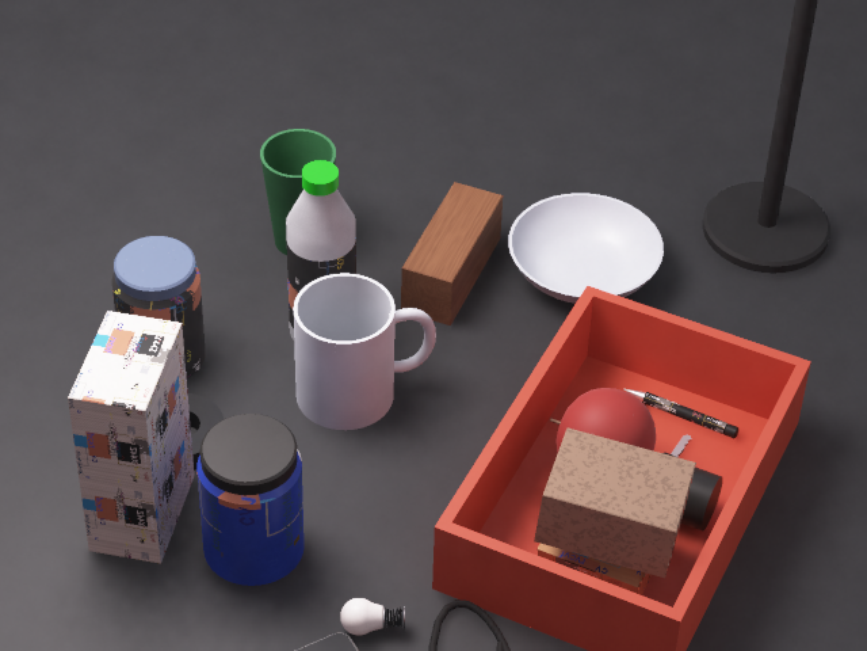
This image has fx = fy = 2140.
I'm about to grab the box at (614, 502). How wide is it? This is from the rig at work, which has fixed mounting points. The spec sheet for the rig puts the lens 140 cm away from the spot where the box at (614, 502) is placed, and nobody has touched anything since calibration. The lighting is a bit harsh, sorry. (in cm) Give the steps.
Depth ≈ 140.0 cm (as stated)
Opposite edges: (547, 484), (680, 520)
Apparent span = sqrt((680 - 547)^2 + (520 - 484)^2) = 138 px
True span = depth * apparent span / focal length = 140.0 * 138 / 2140 = 9.0 cm
